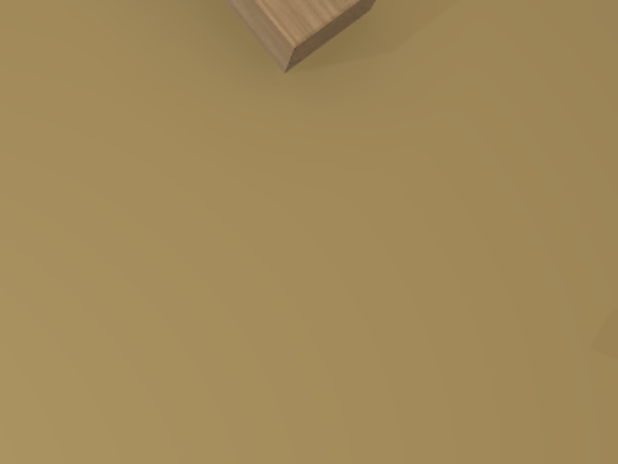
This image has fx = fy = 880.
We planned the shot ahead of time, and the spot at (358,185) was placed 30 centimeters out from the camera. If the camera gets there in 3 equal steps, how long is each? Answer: 10 centimeters.
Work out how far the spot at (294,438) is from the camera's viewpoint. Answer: 28.1 centimeters.
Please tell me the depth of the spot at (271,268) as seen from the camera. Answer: 29 centimeters.
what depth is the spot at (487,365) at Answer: 29.6 centimeters.
